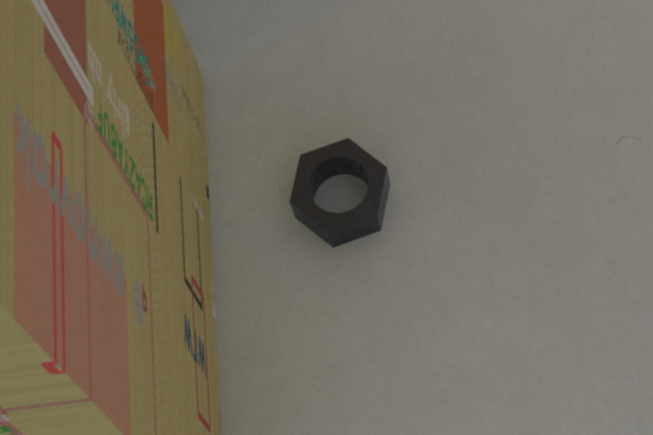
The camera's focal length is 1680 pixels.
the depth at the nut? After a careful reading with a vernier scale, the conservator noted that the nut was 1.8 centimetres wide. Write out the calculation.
Actual size ≈ 1.8 cm (your figure)
Edge pixels: (292, 210), (388, 175)
Apparent size = √((388 − 292)² + (210 − 175)²) = 102 px
Depth = focal length × actual size ÷ apparent size = 1680 × 1.8 ÷ 102 = 29.6 cm
